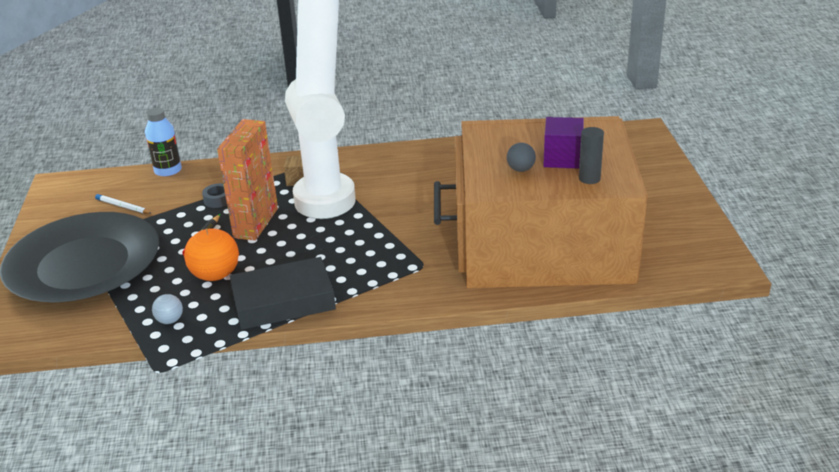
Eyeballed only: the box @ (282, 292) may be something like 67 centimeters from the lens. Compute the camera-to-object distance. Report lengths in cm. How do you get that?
True size ≈ 13.9 cm
Edge pixels: (234, 302), (329, 282)
Apparent size = sqrt((329 - 234)^2 + (302 - 282)^2) = 97 px
Focal length ≈ 980 px
Depth = focal length * true size / apparent size = 980 * 13.9 / 97 = 140.4 cm
